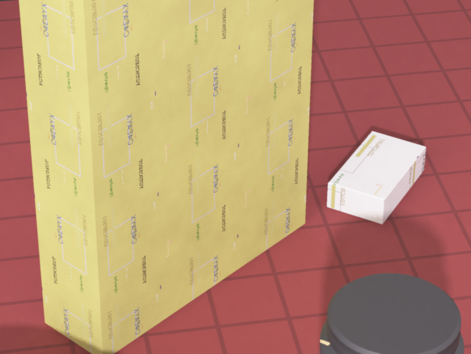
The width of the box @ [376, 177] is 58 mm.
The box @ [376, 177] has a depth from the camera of 1356 mm.
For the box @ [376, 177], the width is 58 mm.
